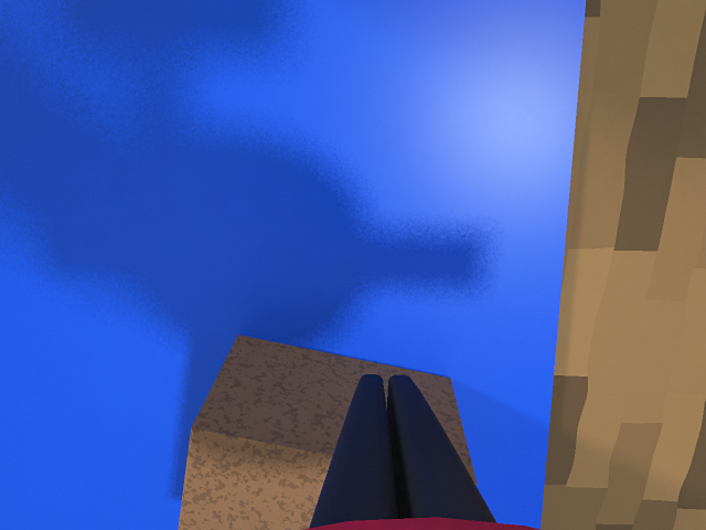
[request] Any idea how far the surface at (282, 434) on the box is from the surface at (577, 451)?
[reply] The straight-line distance between the surface at (282, 434) on the box and the surface at (577, 451) is 12.1cm.
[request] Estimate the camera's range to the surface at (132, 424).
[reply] Along the camera's viewing axis, the surface at (132, 424) is 20.2cm out.
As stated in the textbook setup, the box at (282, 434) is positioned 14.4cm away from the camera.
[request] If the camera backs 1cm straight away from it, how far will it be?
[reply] That would be 15.4cm.
